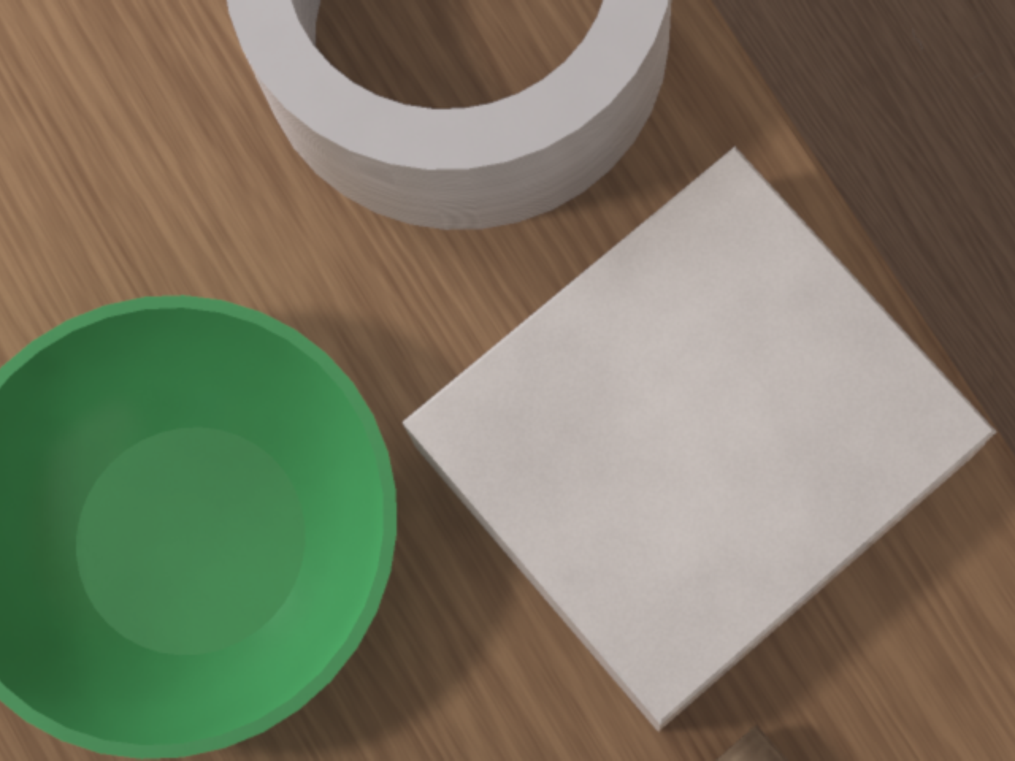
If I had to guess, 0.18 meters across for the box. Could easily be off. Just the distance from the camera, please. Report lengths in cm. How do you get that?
Actual size ~ 10.2 cm
Endpoints: (528, 578), (861, 287)
Size in pixels = sqrt((861 - 528)**2 + (578 - 287)**2) = 442 px
Focal length ~ 2050 px
Distance = focal length * actual size / size in pixels = 2050 * 10.2 / 442 = 47.3 cm
